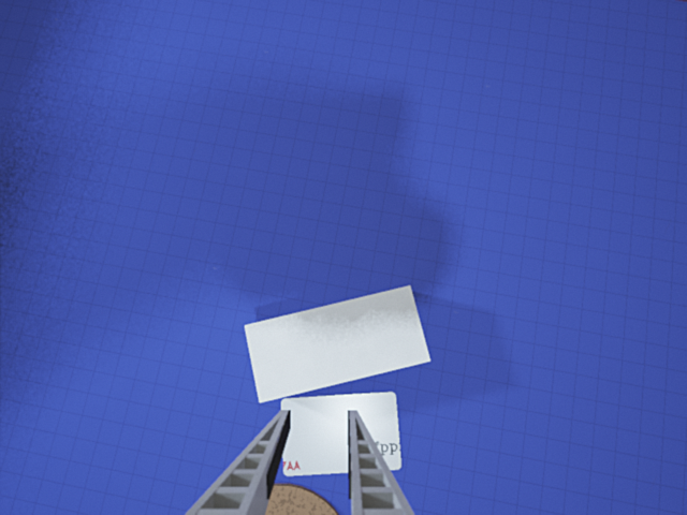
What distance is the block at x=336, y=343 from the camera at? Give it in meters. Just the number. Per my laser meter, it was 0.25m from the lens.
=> 0.25
